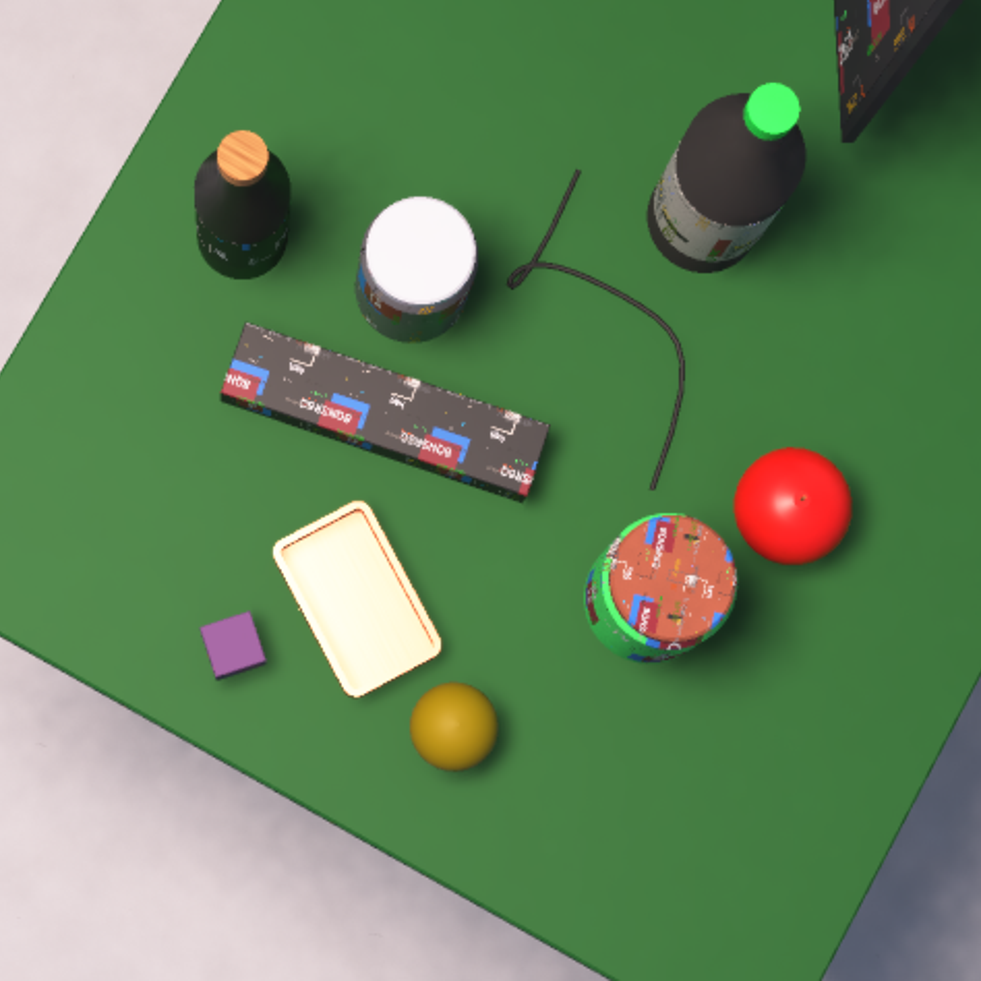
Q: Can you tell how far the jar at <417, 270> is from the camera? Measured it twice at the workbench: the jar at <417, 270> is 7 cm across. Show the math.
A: True size ≈ 7.0 cm (as stated)
Edges: (361, 256), (469, 283)
Apparent size = √((469 − 361)² + (283 − 256)²) = 111 px
Focal length ≈ 3360 px
Depth = focal length × true size / apparent size = 3360 × 7.0 / 111 = 211.9 cm
